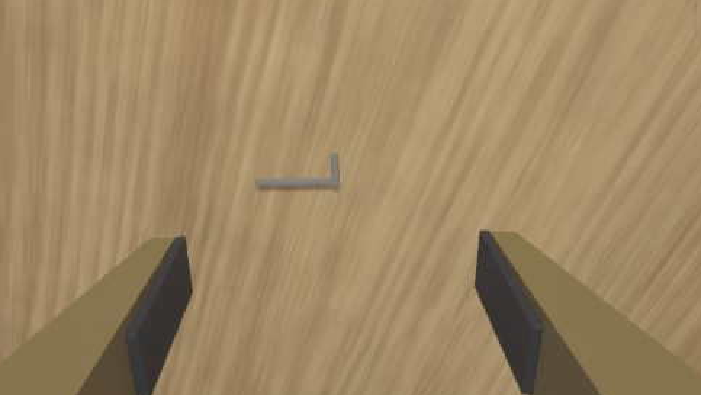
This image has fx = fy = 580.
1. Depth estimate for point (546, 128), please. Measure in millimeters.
The distance from the camera to point (546, 128) is 255 millimetres.
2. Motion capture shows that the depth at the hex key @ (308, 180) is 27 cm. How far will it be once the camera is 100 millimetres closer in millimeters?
That comes to 170 millimetres.
